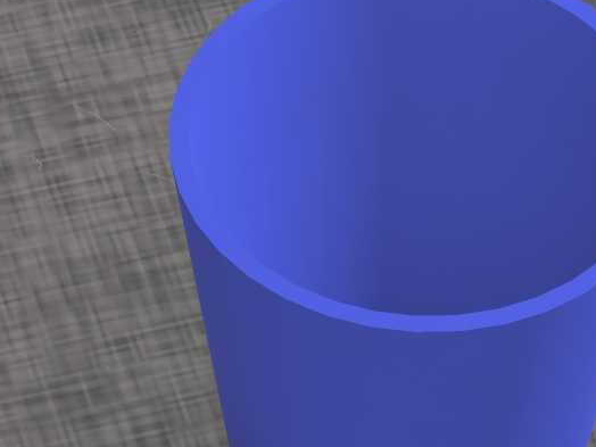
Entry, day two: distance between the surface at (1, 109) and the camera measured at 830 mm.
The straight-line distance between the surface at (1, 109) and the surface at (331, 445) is 116 mm.
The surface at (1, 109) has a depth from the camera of 830 mm.
